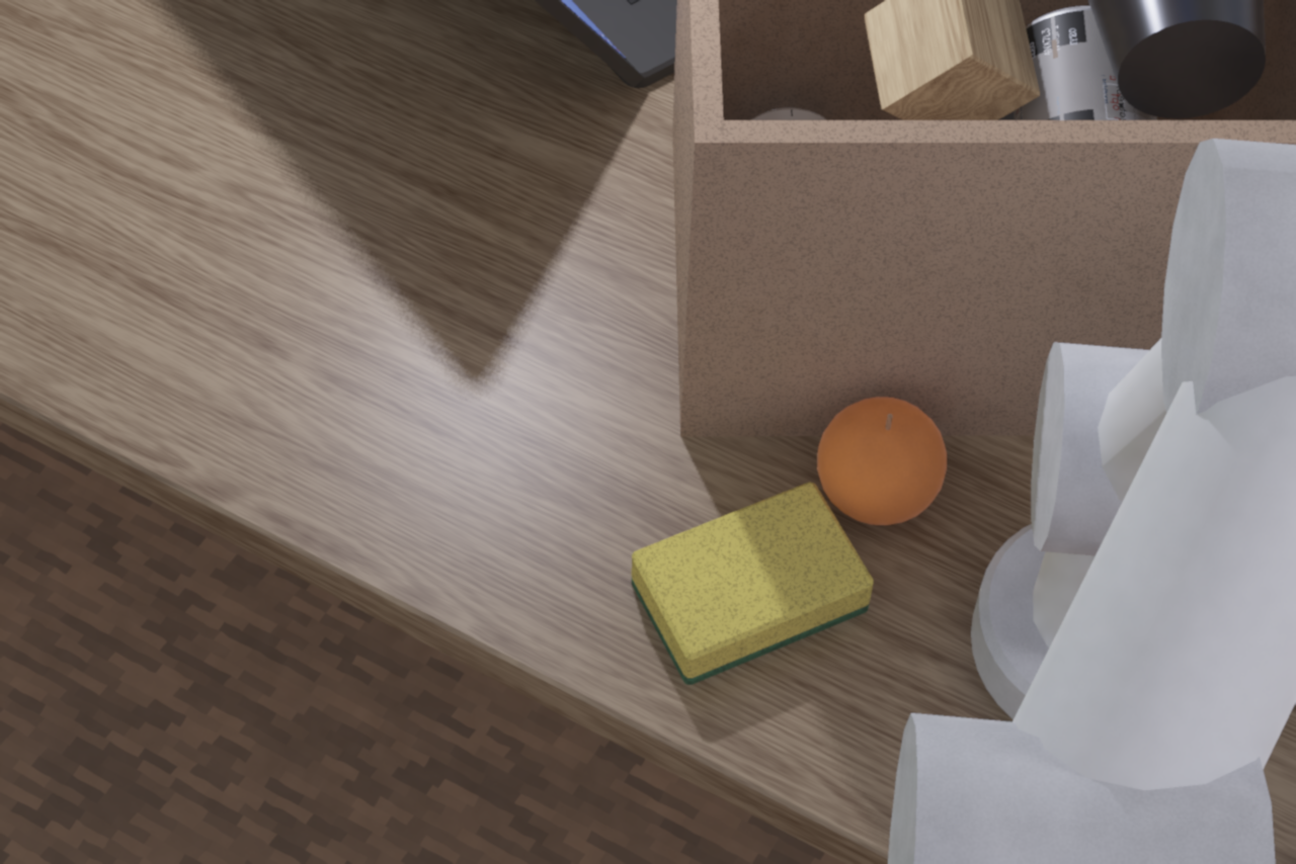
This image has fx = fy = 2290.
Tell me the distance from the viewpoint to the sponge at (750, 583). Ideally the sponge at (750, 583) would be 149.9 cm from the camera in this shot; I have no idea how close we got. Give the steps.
Actual size ≈ 10.0 cm
Opposite edges: (652, 622), (849, 540)
Apparent size = √((849 − 652)² + (622 − 540)²) = 213 px
Depth = focal length × actual size / apparent size = 2290 × 10.0 / 213 = 107.5 cm
